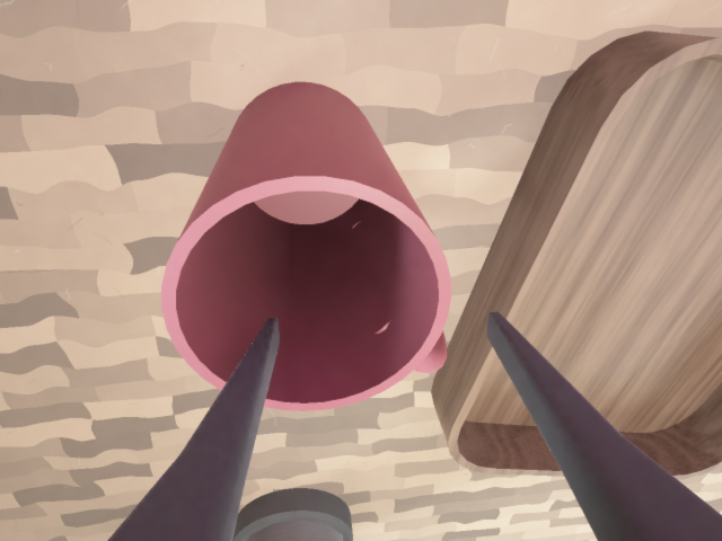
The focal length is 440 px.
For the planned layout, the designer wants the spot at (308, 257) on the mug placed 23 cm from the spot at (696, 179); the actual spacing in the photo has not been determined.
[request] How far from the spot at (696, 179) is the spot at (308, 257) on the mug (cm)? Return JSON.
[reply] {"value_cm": 20}
